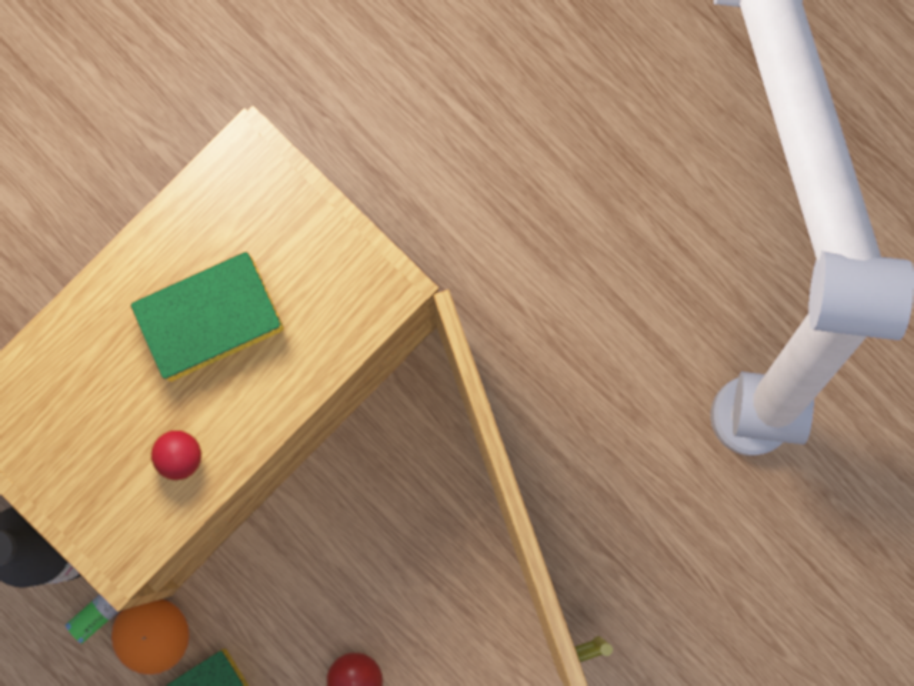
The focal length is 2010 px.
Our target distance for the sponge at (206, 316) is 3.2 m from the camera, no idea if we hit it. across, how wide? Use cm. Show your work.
Distance ≈ 168.9 cm
Edges: (188, 276), (225, 357)
Size in pixels = sqrt((225 - 188)^2 + (357 - 276)^2) = 89 px
Physical size = distance * size in pixels / focal length = 168.9 * 89 / 2010 = 7.5 cm
